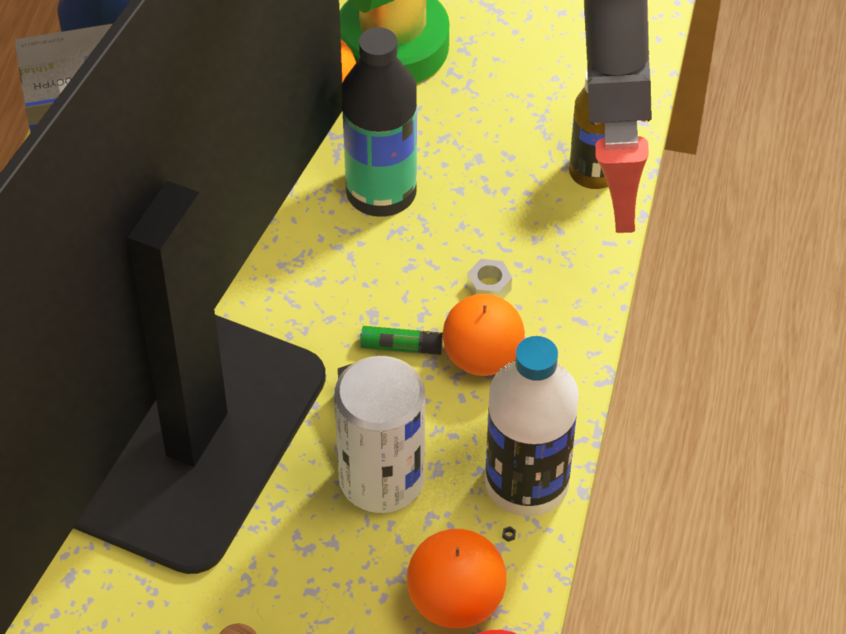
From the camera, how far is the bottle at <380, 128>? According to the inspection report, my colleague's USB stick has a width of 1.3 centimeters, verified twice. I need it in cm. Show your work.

Actual size ≈ 6.0 cm
Edges: (343, 122), (416, 122)
Size in pixels = 416 - 343 = 73 px
Focal length ≈ 2130 px
Distance from the camera = focal length · actual size / size in pixels = 2130 · 6.0 / 73 = 175.1 cm
